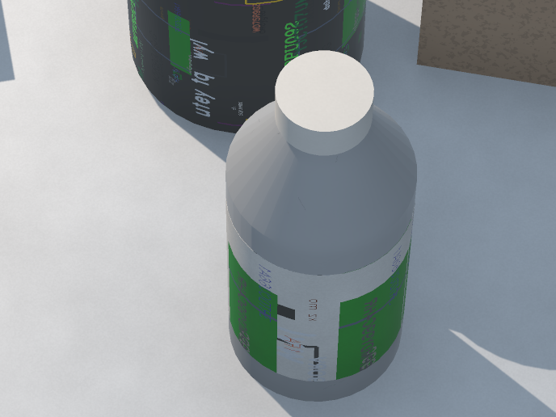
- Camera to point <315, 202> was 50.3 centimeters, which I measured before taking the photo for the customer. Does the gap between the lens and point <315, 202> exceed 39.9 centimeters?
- yes
